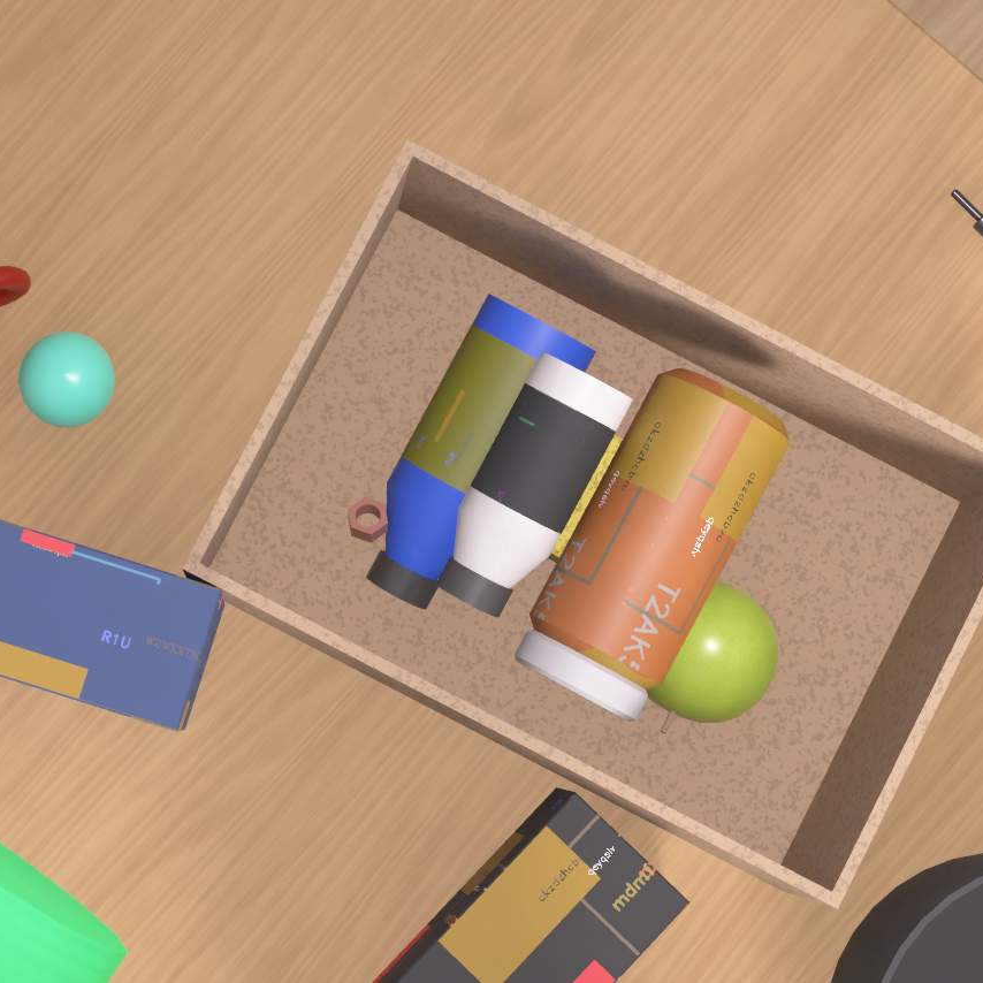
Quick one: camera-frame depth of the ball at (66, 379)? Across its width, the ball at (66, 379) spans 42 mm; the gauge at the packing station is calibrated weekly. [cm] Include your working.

True span ≈ 4.2 cm (given)
Edges: (18, 379), (114, 379)
Span in pixels = 114 - 18 = 96 px
Focal length ≈ 2670 px
Distance = focal length × true span / span in pixels = 2670 × 4.2 / 96 = 116.8 cm
